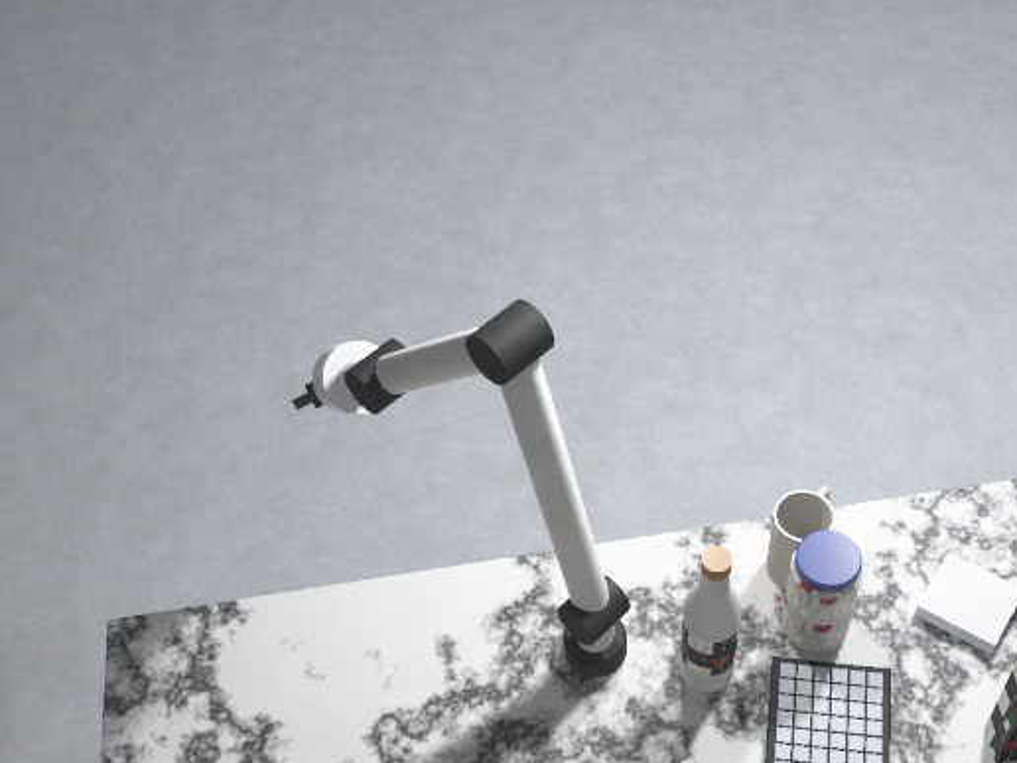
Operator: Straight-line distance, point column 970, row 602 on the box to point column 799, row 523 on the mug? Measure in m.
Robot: Approximately 0.21 m
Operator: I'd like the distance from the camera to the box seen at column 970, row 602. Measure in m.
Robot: Approximately 1.56 m
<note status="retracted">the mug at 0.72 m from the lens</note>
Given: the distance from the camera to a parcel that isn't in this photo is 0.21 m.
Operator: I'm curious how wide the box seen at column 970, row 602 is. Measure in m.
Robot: Approximately 0.09 m
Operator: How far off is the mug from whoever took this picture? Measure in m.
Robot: Approximately 1.59 m
